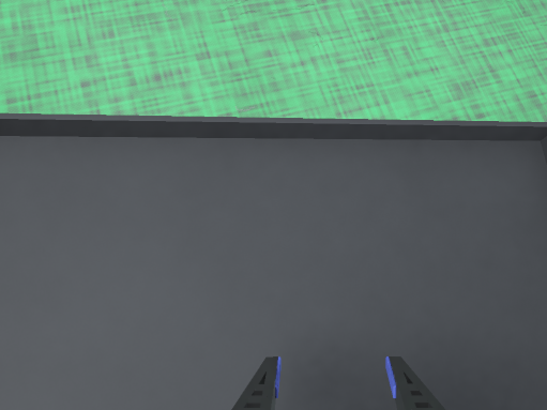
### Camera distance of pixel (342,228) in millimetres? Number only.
237

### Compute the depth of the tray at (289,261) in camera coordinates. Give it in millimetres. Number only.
229

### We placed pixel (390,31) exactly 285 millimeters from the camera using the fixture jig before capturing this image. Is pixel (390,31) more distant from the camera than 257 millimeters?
Yes

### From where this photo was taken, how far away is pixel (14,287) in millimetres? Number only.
214

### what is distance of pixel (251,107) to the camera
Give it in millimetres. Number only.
258

